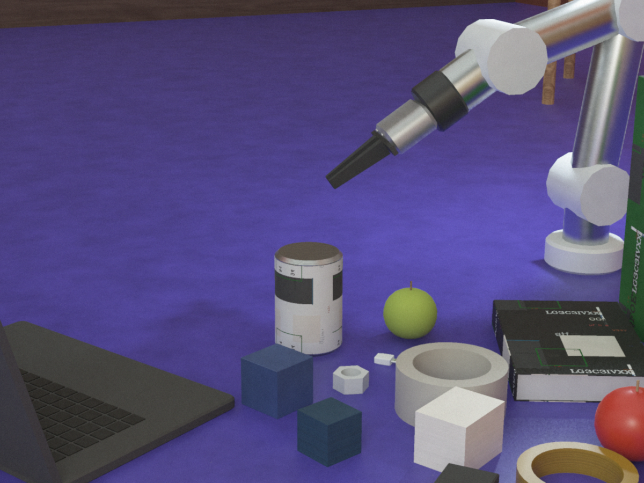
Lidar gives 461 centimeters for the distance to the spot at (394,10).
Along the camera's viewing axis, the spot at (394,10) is 461 centimeters out.
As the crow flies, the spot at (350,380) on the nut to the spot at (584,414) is 24 centimeters.
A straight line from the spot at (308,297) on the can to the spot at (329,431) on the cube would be 25 centimeters long.
